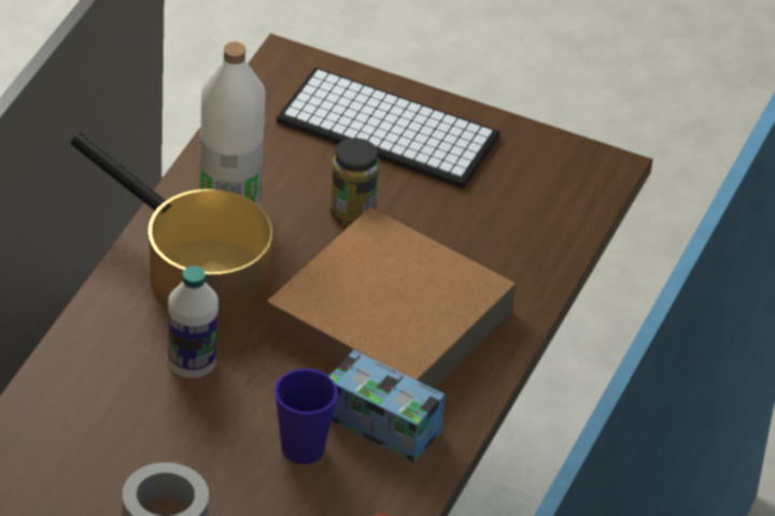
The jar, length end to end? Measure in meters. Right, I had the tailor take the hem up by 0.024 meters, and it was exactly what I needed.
Approx. 0.12 meters.

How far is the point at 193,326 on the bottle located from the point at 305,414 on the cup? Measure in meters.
Approx. 0.22 meters.

